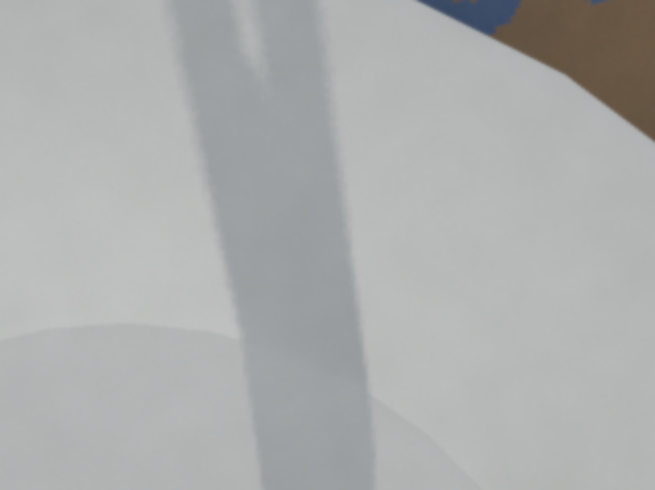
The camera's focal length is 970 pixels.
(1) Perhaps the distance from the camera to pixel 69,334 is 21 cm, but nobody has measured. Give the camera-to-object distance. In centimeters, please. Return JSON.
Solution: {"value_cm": 13.6}
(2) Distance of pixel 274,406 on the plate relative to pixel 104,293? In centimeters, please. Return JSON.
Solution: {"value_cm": 2.8}
